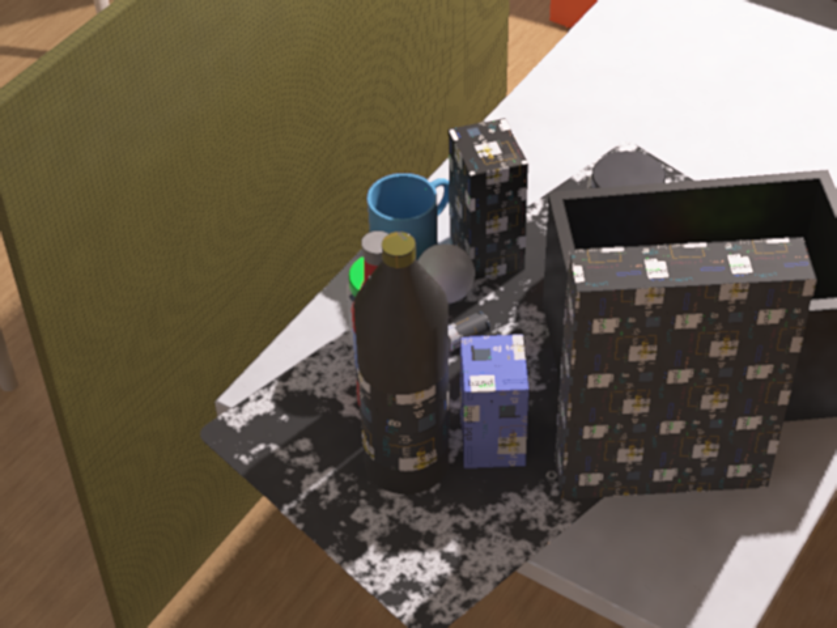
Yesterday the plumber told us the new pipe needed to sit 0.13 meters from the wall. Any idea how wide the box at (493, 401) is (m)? 0.07
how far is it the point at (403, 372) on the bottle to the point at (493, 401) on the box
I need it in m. 0.12
